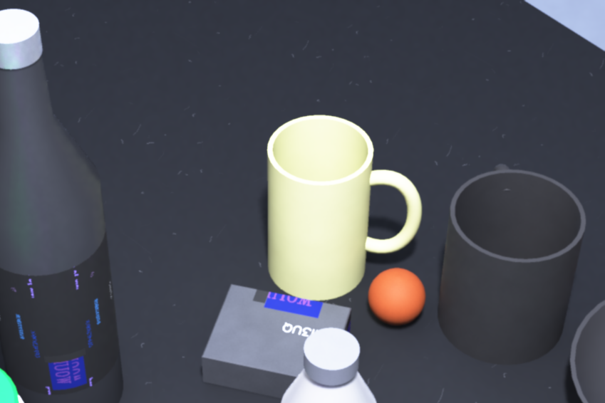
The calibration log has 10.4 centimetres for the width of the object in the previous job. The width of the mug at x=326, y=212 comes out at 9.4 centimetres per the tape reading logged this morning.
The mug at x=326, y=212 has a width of 9.4 centimetres.
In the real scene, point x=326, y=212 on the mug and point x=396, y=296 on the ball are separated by 6.8 centimetres, point to point.
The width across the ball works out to 3.4 centimetres.
